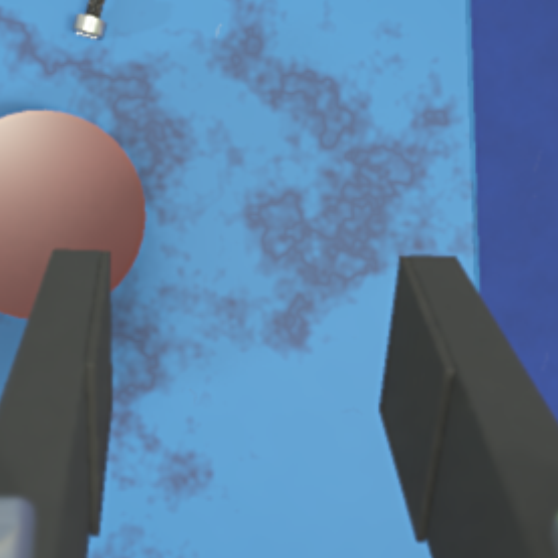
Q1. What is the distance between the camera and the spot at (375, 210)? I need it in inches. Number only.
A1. 9

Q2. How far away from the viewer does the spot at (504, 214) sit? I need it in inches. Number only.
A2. 41

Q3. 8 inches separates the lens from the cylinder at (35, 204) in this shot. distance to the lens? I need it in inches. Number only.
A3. 8

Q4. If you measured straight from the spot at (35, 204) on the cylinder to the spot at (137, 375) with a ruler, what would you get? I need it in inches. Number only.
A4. 2

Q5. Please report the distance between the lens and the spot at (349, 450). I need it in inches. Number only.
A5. 9

